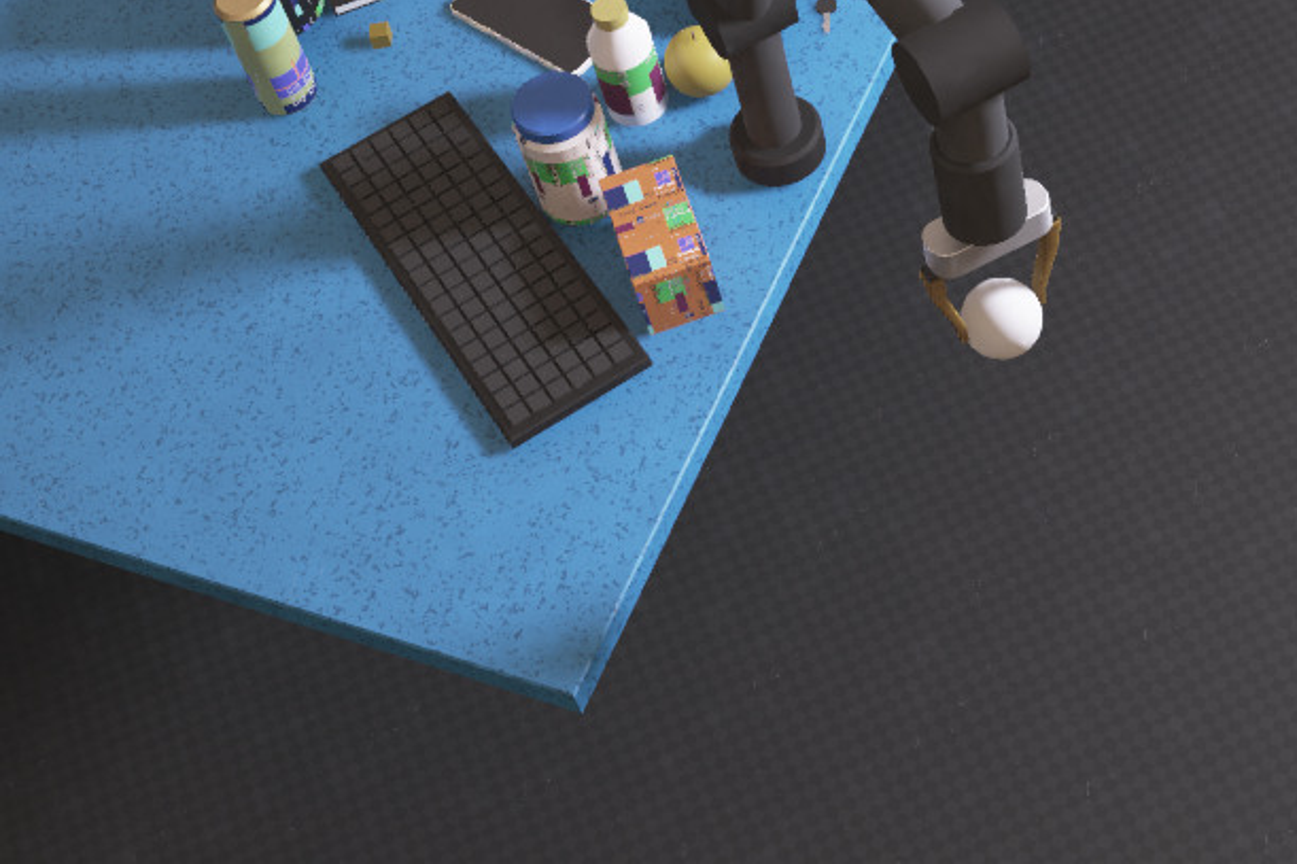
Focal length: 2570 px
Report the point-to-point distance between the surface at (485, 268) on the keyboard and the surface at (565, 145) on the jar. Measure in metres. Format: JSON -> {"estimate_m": 0.14}
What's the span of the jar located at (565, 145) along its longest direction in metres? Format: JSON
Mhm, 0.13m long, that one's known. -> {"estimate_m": 0.13}
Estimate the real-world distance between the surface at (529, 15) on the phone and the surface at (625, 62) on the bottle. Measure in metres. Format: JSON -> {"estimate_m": 0.18}
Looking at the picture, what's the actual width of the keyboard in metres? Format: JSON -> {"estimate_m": 0.13}
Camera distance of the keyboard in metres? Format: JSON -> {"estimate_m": 2.1}
